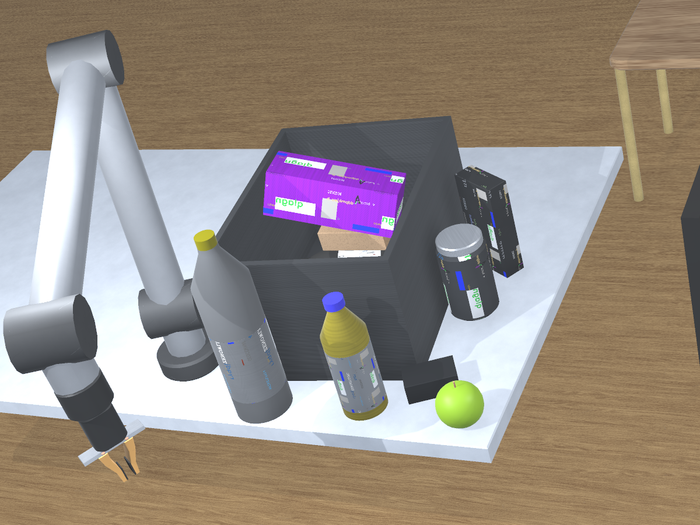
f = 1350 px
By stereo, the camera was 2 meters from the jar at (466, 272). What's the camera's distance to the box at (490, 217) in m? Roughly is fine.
2.1
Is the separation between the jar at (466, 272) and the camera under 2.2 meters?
yes
